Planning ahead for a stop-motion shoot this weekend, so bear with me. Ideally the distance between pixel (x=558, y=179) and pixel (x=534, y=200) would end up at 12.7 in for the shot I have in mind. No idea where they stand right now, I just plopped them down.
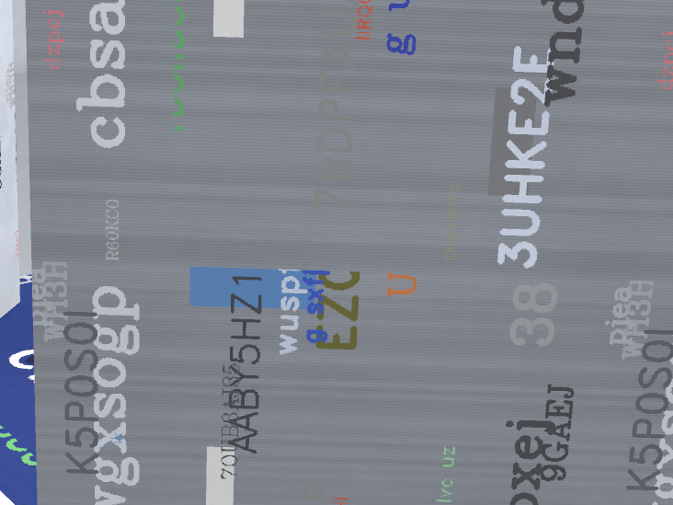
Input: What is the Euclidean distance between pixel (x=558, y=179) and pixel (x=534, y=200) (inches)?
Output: 0.2 in
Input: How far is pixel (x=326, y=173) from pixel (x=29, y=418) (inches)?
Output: 15.8 in
